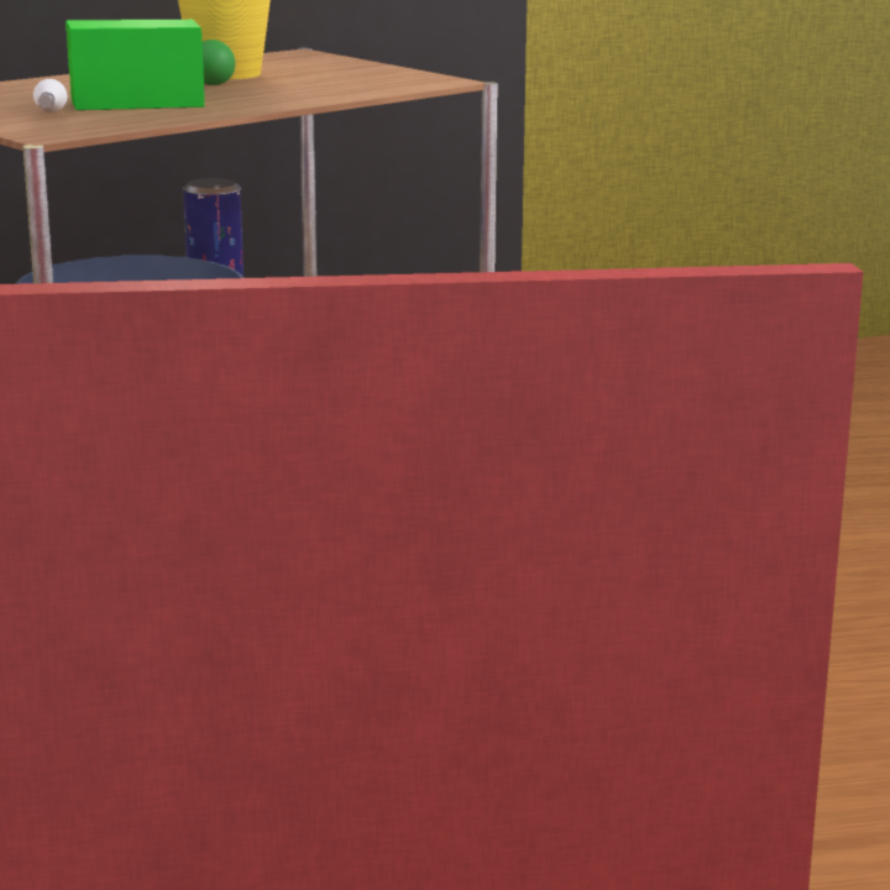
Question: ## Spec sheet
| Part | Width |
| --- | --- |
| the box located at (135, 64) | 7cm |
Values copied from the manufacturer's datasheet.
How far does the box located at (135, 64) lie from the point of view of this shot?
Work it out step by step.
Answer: True size = 7.0 cm (as stated)
Edge pixels: (134, 20), (136, 108)
Apparent size = sqrt((136 - 134)^2 + (108 - 20)^2) = 88 px
Focal length ≈ 1800 px
Distance = focal length * true size / apparent size = 1800 * 7.0 / 88 = 143.2 cm
